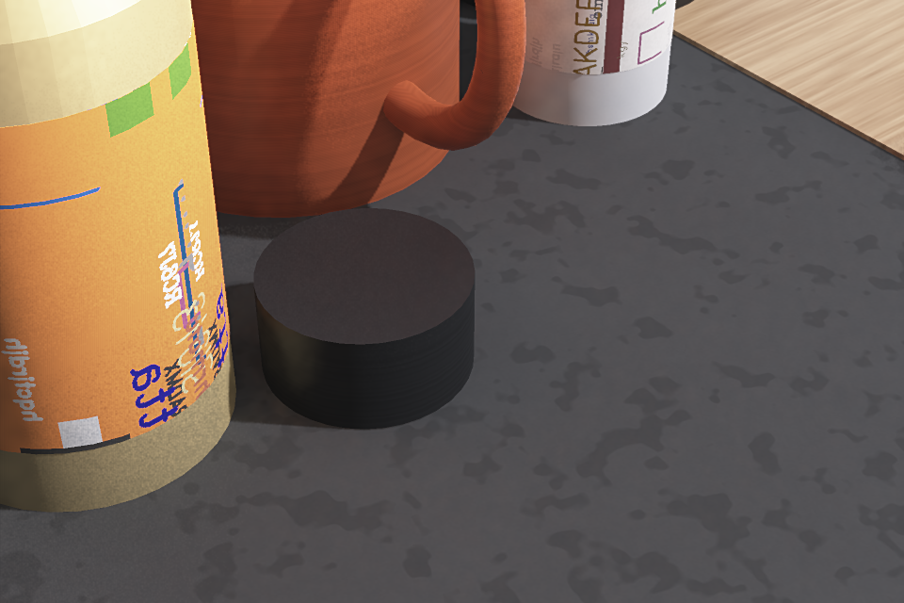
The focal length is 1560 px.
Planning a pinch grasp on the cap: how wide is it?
About 1.7 inches.
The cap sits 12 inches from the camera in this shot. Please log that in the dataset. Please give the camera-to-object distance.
12 inches.
